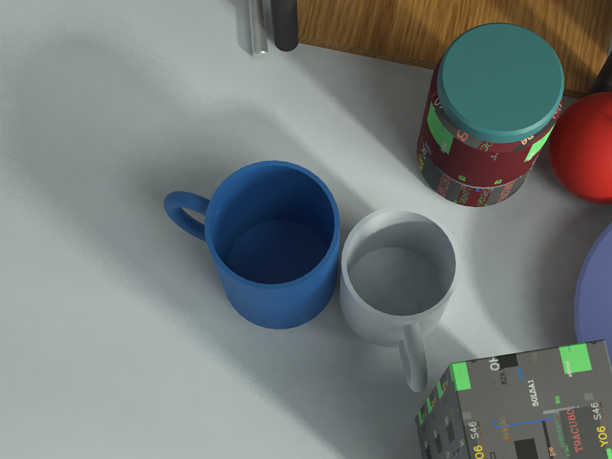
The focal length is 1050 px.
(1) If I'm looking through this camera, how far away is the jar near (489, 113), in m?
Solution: 0.602m
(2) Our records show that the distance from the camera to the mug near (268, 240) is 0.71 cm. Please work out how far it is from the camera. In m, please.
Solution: Roughly 0.709m. The 0.71 cm figure must have the wrong number or unit.
